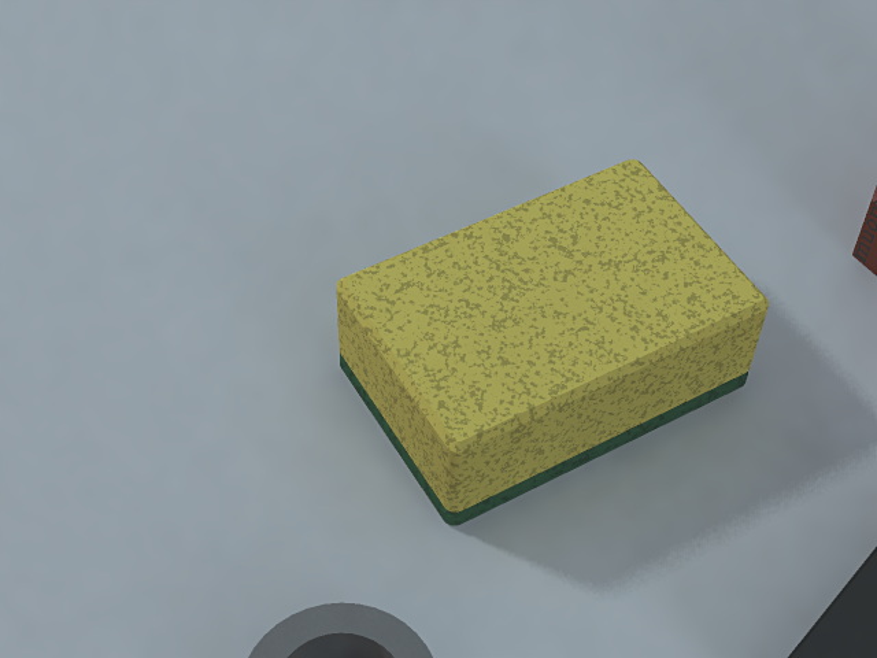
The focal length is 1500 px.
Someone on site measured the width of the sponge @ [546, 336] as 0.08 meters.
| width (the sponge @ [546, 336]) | 0.08 meters. |
